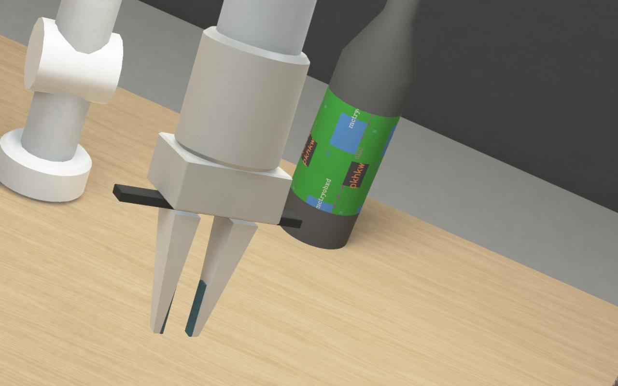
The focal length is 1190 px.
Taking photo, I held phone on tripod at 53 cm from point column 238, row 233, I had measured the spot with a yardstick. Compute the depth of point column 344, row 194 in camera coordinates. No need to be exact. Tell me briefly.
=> Depth: 88 cm.
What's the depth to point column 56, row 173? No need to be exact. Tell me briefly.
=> Depth: 80 cm.
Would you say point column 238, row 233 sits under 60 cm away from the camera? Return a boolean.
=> true
